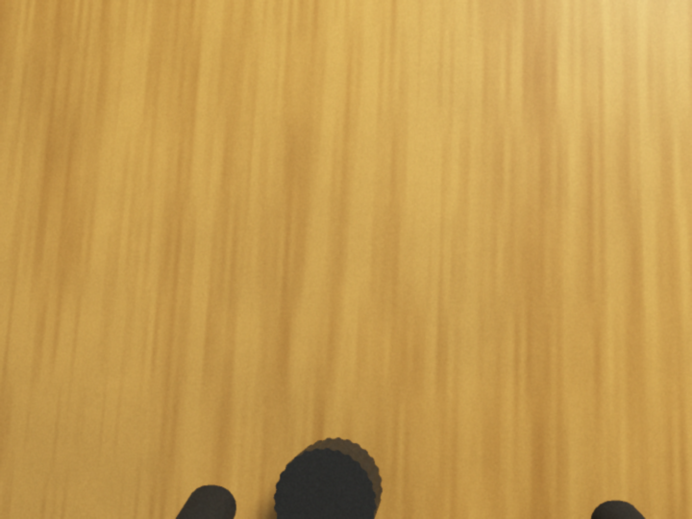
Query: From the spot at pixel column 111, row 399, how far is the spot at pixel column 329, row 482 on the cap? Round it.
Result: ~7 centimeters.
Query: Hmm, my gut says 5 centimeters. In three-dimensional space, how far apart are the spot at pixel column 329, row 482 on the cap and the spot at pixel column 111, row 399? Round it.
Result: ~7 centimeters.
